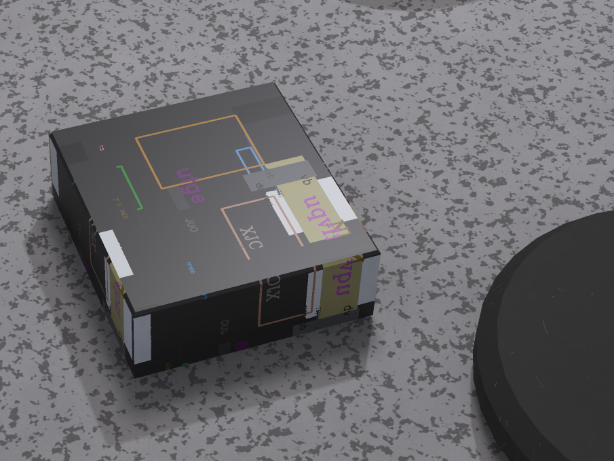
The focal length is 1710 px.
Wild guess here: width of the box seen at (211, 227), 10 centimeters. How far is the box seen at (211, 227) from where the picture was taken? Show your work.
Physical size: about 7.8 cm
Edges: (80, 258), (341, 188)
Size in the image = sqrt((341 - 80)^2 + (258 - 188)^2) = 270 px
Distance = focal length * physical size / size in the image = 1710 * 7.8 / 270 = 49.4 cm
